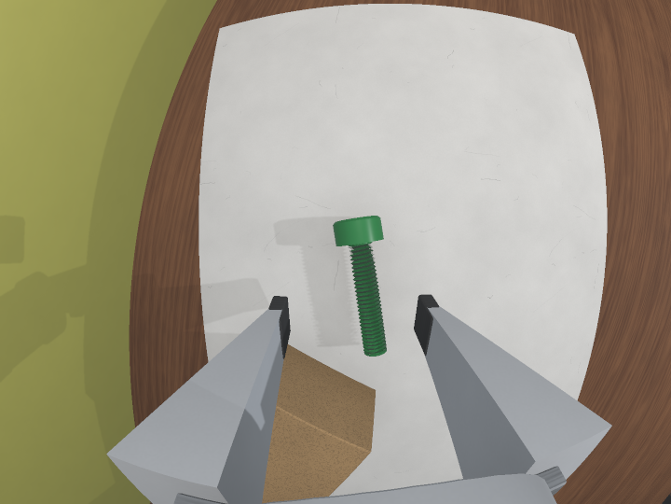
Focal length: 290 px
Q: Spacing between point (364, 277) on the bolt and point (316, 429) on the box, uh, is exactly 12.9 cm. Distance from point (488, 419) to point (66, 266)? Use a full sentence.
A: Point (66, 266) and point (488, 419) are 84.7 cm apart.
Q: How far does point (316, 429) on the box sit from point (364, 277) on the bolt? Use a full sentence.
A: The vector from point (364, 277) on the bolt to point (316, 429) on the box has a length of 12.9 cm.
